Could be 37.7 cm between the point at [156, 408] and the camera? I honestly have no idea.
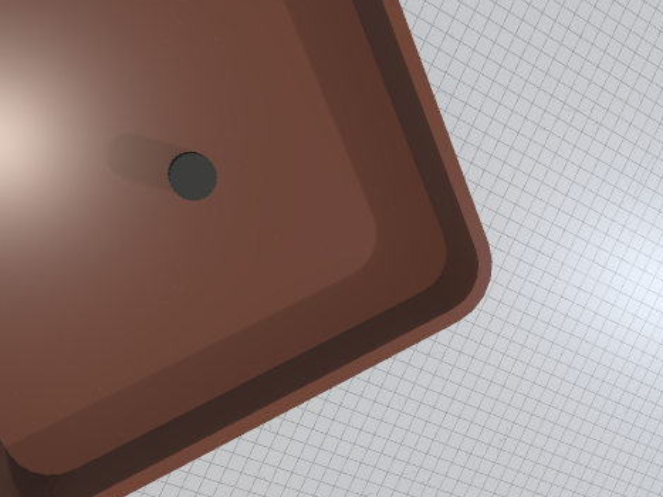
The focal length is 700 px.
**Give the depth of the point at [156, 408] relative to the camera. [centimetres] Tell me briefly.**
Roughly 33.8 cm from the viewpoint.

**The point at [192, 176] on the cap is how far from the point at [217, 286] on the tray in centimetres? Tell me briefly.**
~6 cm

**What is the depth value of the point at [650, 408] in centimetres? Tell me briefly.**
It's about 41.6 cm away.

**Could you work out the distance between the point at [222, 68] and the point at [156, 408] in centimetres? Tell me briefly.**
The distance is about 16.4 cm.

